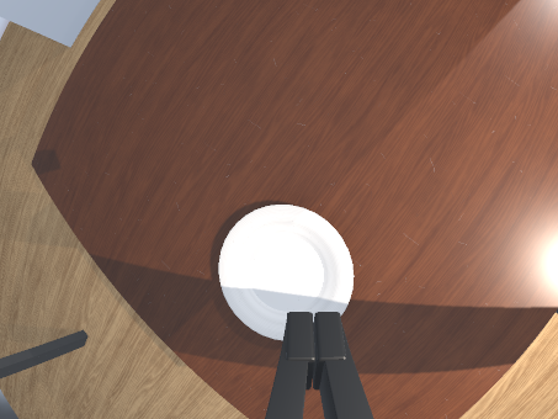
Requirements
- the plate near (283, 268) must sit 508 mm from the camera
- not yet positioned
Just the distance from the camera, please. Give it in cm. 44.6
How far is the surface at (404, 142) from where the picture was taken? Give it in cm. 39.5
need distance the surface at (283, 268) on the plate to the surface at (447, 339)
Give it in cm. 25.8
